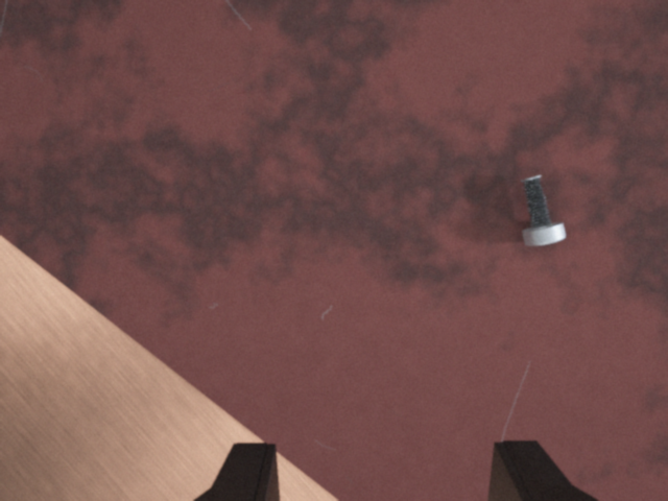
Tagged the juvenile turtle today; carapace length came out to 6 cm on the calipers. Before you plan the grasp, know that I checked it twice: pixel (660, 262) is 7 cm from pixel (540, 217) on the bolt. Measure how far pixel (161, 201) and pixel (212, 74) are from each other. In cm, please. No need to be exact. roughly 8 cm
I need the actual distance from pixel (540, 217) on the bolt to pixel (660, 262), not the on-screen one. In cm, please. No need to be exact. 7 cm
